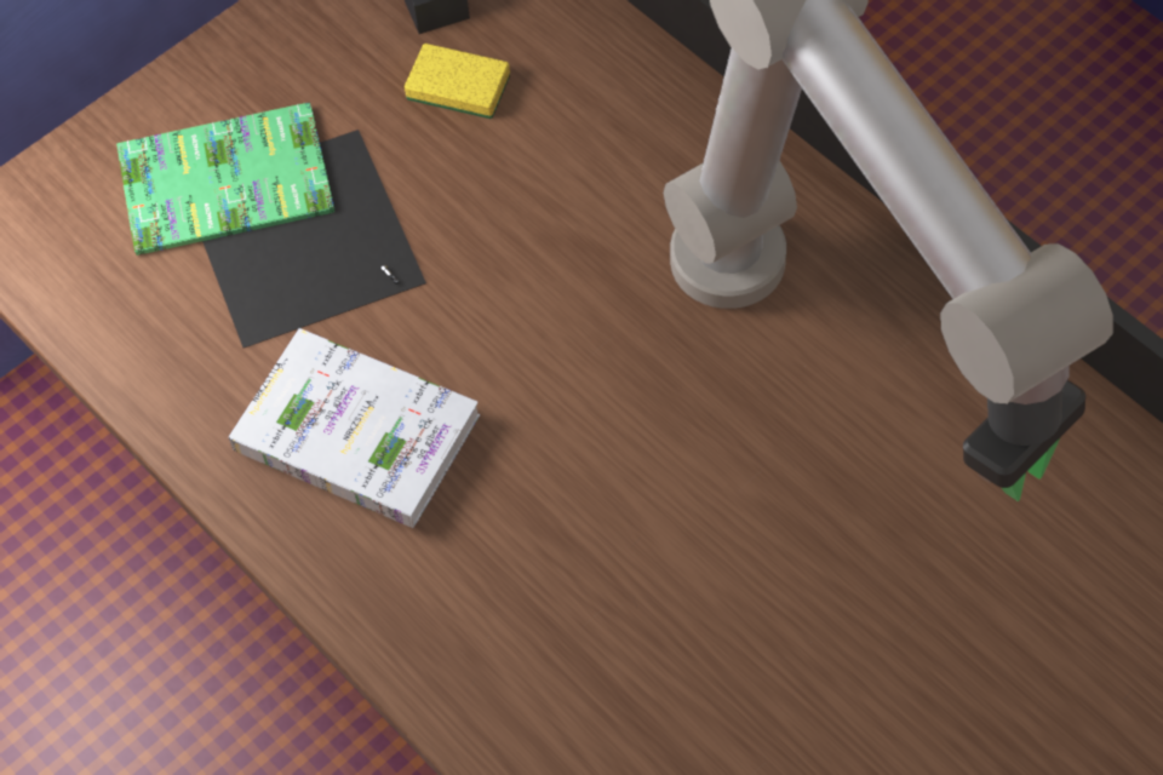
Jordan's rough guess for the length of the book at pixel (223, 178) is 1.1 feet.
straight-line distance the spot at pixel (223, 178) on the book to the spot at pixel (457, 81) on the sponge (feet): 1
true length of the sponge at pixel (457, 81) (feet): 0.4
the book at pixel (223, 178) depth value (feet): 8.8
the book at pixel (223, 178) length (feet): 0.8
